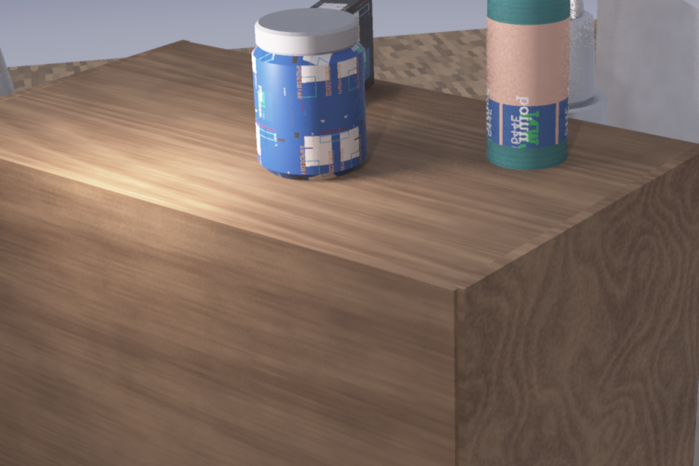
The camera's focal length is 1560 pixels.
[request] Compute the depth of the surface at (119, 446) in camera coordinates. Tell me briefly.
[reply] The distance between the lens and the surface at (119, 446) is 107.7cm.
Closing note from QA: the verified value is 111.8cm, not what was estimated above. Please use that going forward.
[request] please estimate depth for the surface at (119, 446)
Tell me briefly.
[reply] The surface at (119, 446) sits 111.8cm from the camera.
